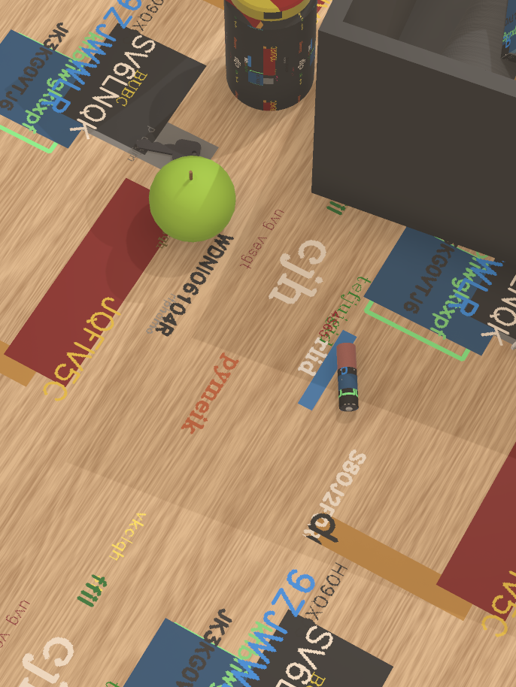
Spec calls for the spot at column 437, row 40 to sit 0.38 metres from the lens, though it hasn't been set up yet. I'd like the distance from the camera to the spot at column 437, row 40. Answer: 1.62 metres
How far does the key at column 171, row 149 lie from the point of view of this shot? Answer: 1.57 metres
